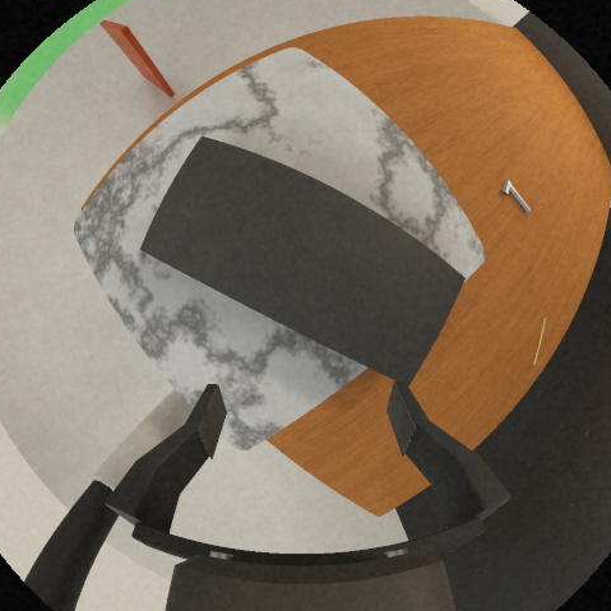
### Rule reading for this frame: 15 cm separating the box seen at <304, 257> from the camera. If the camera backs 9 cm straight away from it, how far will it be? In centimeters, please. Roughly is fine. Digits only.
24

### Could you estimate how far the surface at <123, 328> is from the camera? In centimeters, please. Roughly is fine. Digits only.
89

